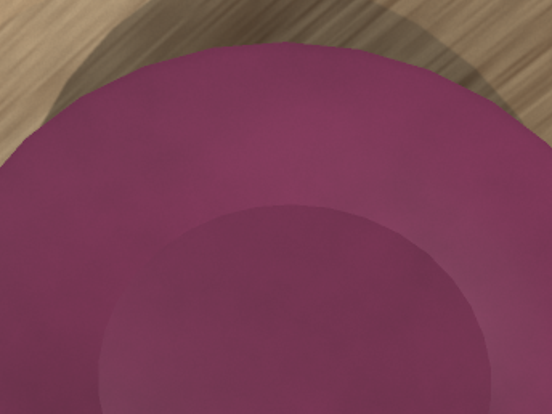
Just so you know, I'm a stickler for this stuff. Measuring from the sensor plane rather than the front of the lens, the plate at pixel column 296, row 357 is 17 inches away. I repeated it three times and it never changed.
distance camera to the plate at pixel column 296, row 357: 17 inches.
